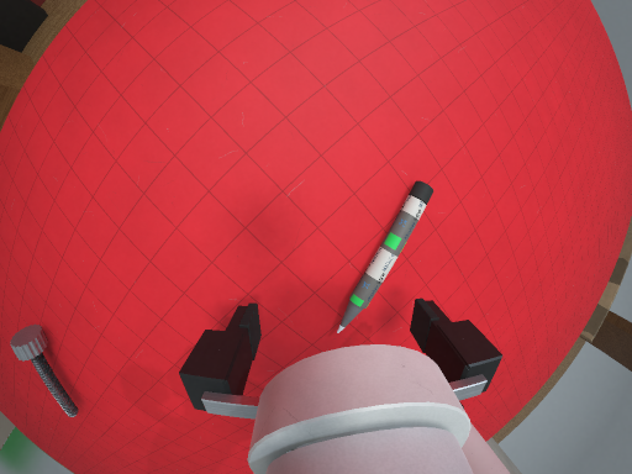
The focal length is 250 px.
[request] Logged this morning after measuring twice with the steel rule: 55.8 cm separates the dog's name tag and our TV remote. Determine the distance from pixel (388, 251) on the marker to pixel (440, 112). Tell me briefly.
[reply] About 11.9 cm apart.
